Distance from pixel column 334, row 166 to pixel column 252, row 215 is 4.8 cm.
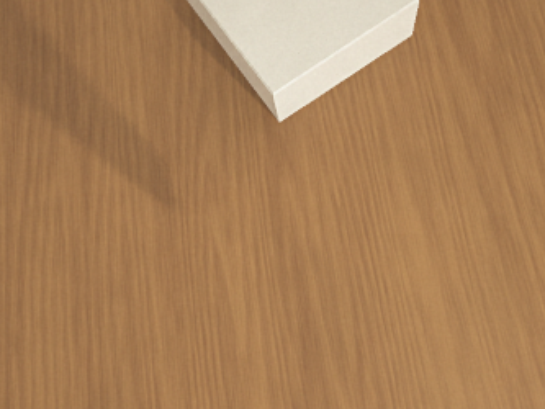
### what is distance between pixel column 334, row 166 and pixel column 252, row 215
4.8 cm.

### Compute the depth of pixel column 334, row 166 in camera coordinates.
~24 cm.

